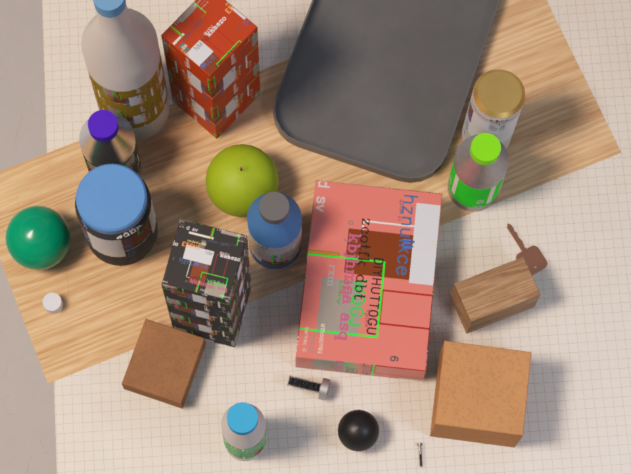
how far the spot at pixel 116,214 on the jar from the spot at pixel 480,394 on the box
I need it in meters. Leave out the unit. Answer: 0.41
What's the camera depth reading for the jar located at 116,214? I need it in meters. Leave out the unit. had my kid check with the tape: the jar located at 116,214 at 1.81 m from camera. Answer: 1.81
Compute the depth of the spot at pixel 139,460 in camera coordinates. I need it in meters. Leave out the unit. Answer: 1.87
